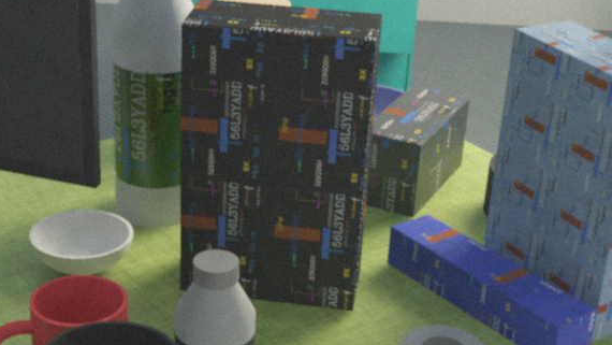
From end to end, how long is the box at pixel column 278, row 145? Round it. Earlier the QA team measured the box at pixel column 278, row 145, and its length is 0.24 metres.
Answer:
0.24 metres
